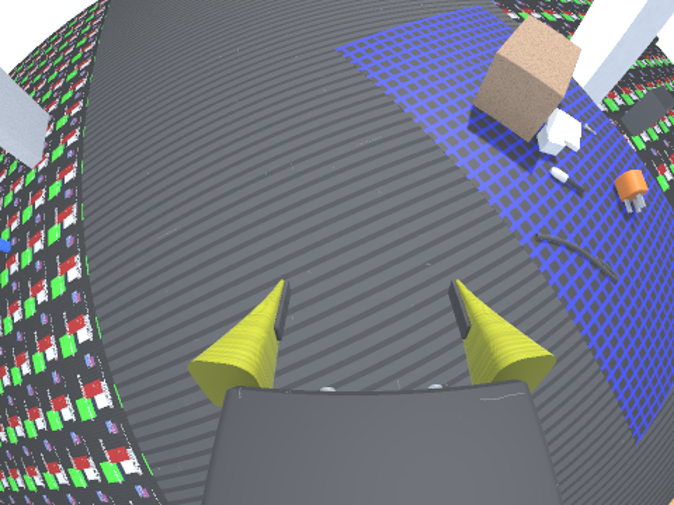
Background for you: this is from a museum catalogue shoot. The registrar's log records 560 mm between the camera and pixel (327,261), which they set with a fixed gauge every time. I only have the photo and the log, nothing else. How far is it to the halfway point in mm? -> 280 mm
